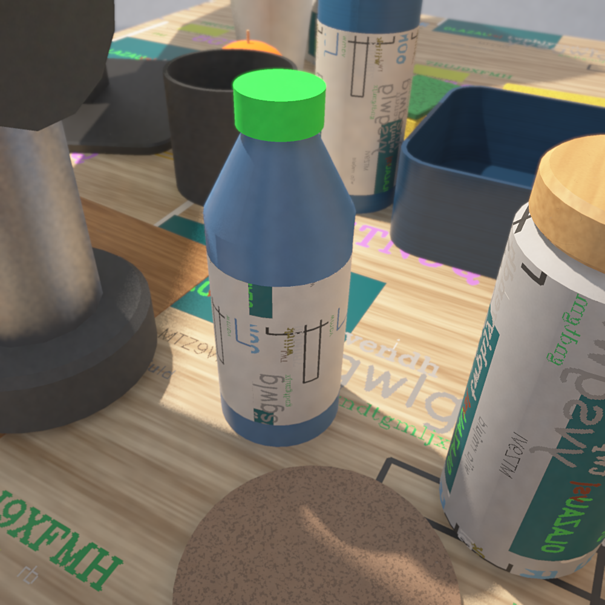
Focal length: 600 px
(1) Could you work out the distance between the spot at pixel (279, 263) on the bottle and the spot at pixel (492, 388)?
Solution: Close to 8 cm.
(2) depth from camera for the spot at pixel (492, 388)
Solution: Approximately 18.4 cm.
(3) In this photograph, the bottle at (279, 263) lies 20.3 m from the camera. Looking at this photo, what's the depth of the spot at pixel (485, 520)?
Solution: Looks like 20.9 cm.
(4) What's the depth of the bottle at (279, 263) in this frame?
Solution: About 20.3 cm, going by the photo. Is 20.3 m a typo?
